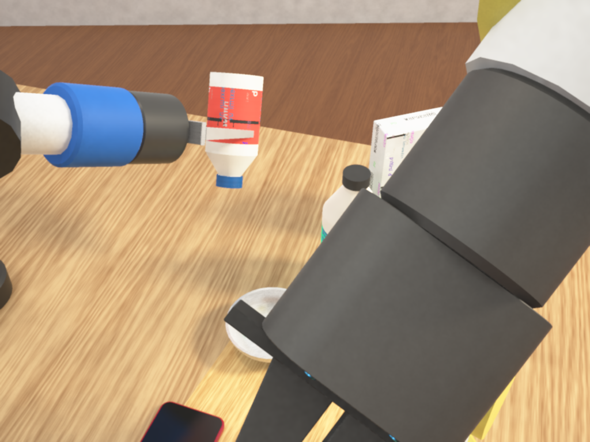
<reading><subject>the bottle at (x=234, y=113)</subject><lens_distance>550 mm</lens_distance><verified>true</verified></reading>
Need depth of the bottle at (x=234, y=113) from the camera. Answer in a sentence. The distance from the camera to the bottle at (x=234, y=113) is 550 mm.
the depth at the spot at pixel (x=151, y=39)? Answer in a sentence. Measured from the camera, the spot at pixel (x=151, y=39) is 2427 mm away.
